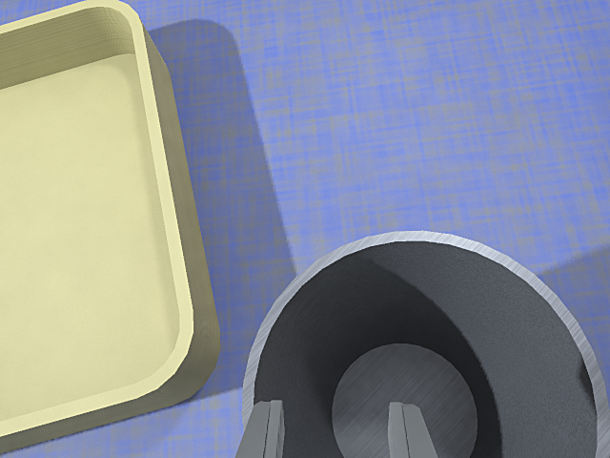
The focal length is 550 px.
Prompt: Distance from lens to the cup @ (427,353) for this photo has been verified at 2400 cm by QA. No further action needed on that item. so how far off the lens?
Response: That 2400 cm doesn't fit this picture. I'd estimate 22.9 cm.

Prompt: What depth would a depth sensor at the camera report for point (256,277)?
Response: 25.4 cm.

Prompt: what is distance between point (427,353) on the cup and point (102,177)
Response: 17.9 cm.

